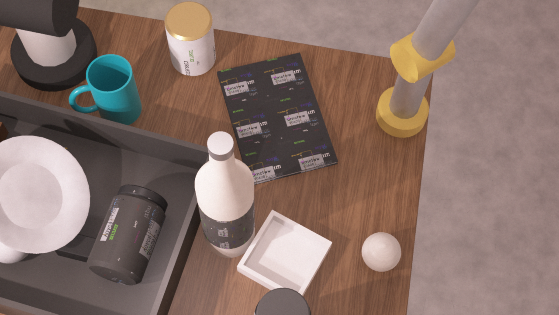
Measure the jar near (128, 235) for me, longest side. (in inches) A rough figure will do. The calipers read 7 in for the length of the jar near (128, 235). 7 in
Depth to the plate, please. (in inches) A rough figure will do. About 54 in
